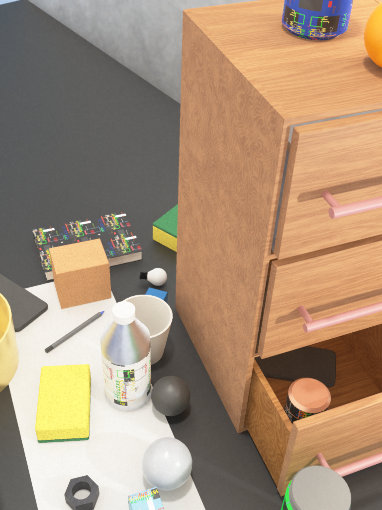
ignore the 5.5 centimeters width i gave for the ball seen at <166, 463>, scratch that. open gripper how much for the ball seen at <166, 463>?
6.5 centimeters.
